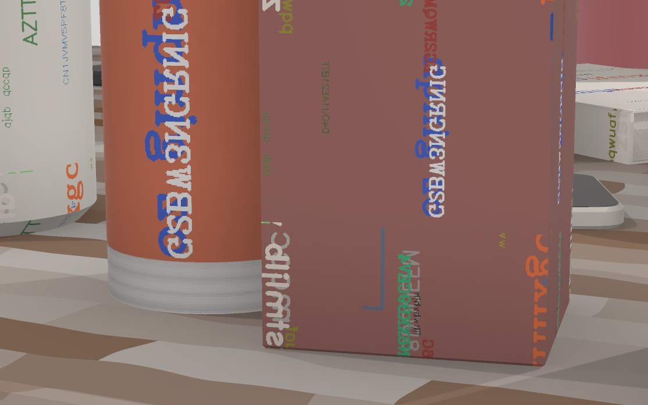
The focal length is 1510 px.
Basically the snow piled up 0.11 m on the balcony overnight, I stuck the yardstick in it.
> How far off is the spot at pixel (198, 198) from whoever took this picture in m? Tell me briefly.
The depth is 0.419 m.
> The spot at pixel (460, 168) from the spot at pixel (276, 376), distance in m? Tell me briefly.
About 0.068 m, straight-line.
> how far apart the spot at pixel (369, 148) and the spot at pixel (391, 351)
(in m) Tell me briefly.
About 0.052 m apart.
